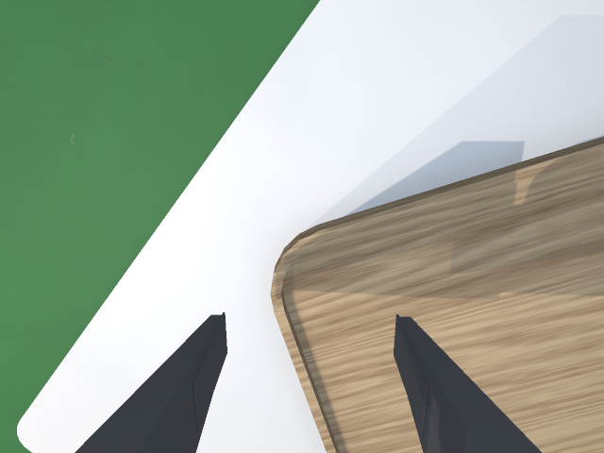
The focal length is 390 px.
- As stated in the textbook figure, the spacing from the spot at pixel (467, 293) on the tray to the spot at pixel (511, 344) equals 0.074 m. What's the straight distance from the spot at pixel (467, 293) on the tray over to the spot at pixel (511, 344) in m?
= 0.074
